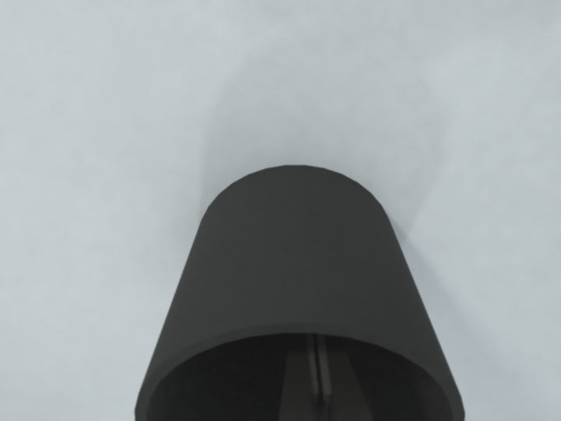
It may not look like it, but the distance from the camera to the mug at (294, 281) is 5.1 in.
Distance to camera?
5.1 in
